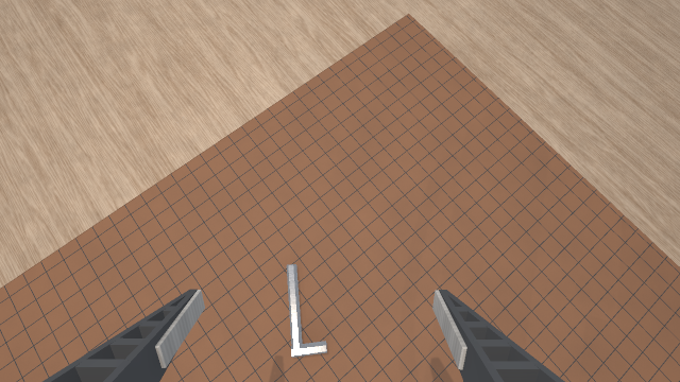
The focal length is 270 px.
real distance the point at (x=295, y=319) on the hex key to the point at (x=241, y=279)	55 mm
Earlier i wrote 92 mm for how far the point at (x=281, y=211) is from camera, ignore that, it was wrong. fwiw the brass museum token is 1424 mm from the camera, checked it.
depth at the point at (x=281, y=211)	233 mm
